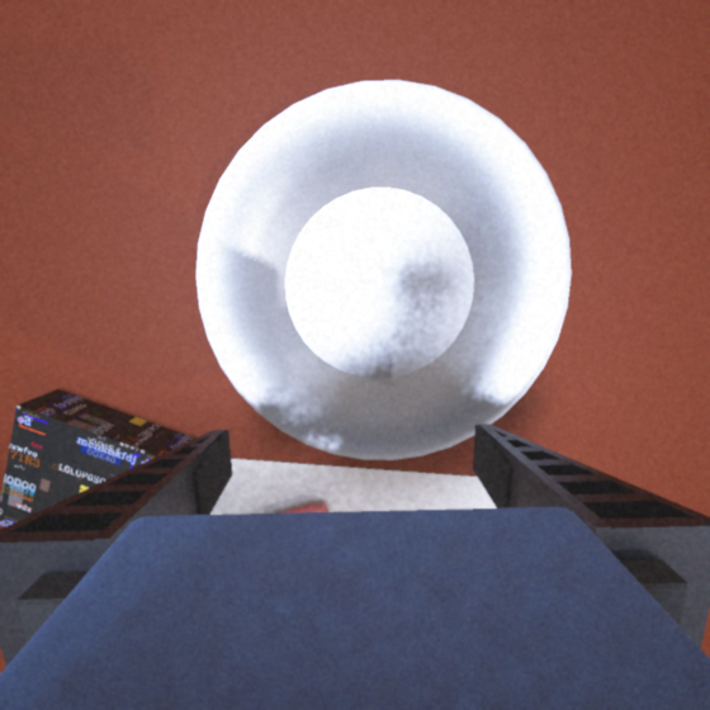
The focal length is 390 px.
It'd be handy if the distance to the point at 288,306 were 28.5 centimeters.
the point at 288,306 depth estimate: 16.6 centimeters
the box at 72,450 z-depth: 16.5 centimeters
